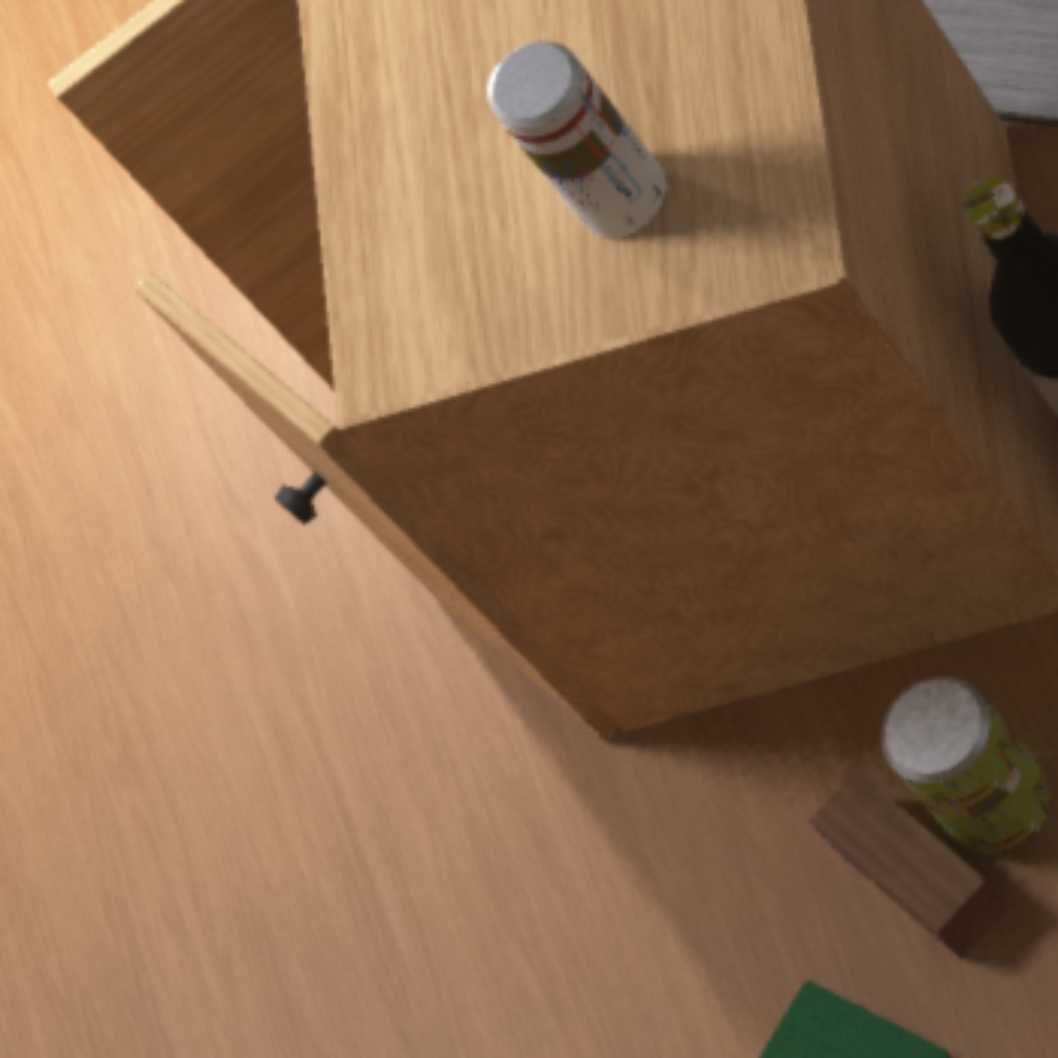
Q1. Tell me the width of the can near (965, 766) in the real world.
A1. around 0.06 metres

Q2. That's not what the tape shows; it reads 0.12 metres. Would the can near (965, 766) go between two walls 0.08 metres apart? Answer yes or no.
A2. no

